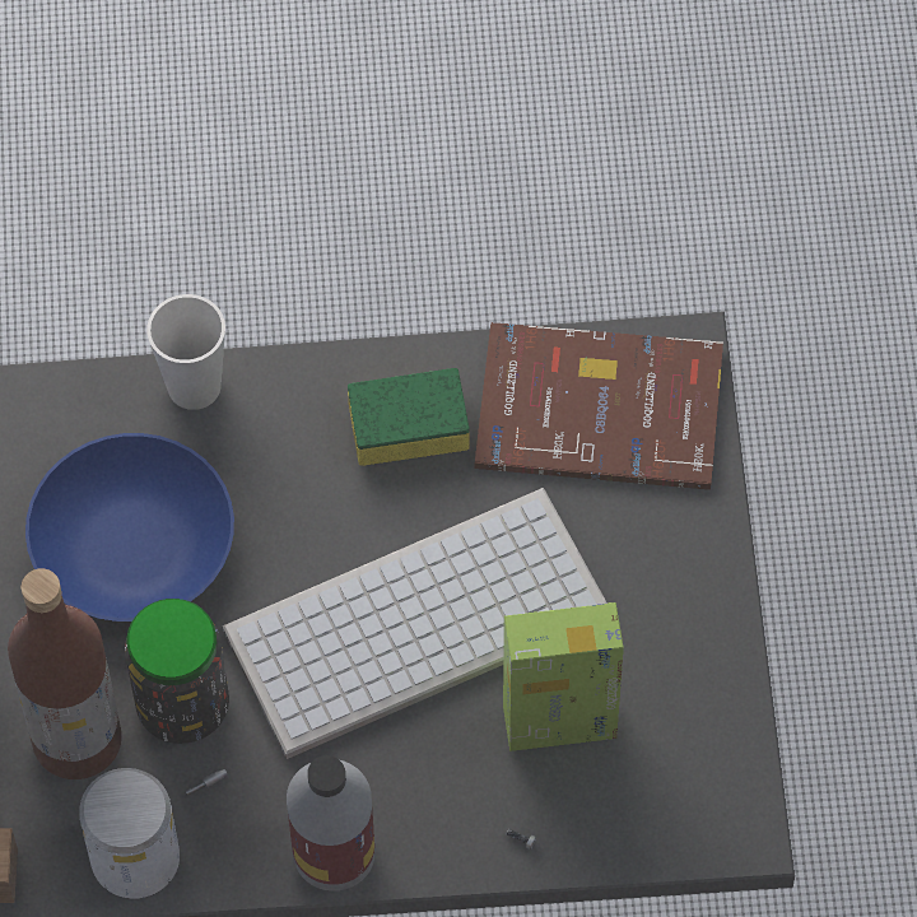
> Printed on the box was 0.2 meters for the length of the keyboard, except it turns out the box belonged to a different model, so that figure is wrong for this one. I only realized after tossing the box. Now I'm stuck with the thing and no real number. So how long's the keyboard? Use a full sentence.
The longest visible dimension of the keyboard is 0.3 meters.
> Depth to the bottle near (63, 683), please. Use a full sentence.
The distance from the camera to the bottle near (63, 683) is 3.1 meters.
